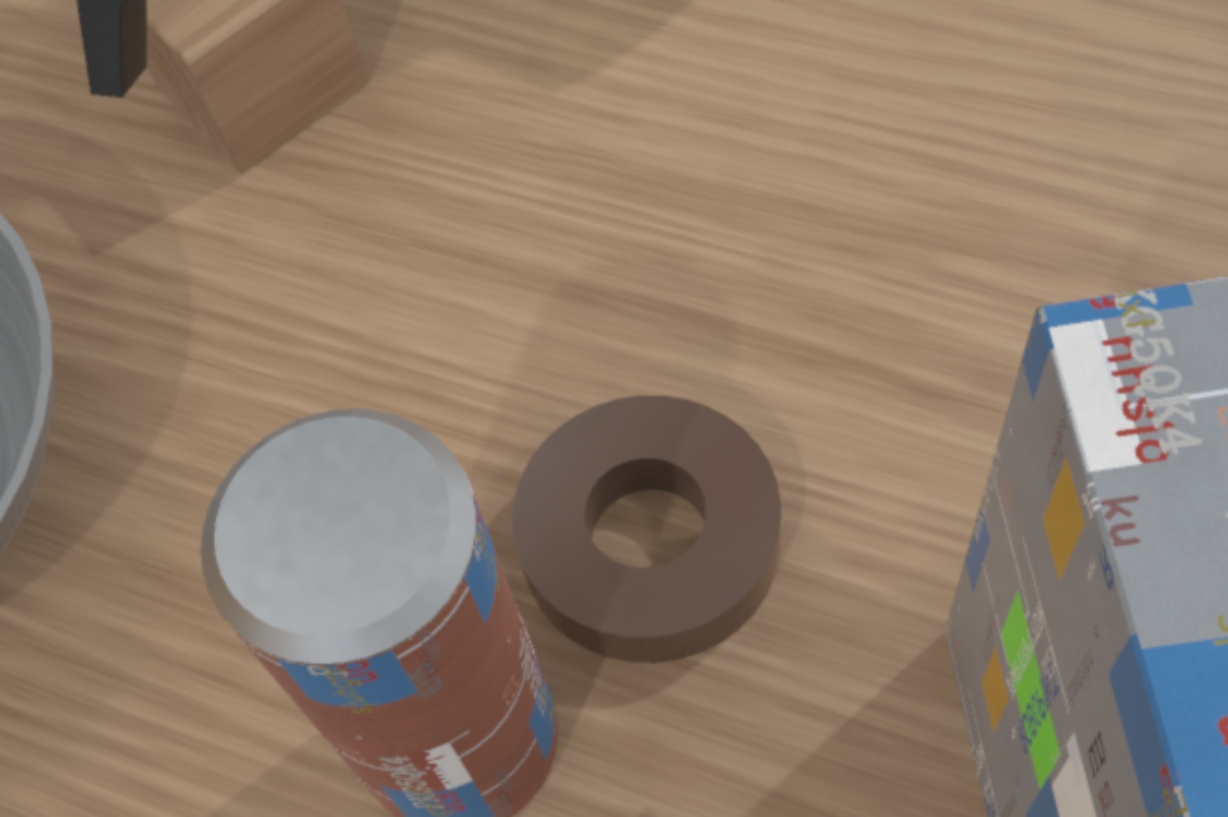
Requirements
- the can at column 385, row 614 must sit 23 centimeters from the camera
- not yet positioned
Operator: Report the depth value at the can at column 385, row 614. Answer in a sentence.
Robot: The camera is 28 centimeters from the can at column 385, row 614.
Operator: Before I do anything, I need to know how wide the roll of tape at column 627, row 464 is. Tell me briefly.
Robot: Around 7 centimeters, I'd say.
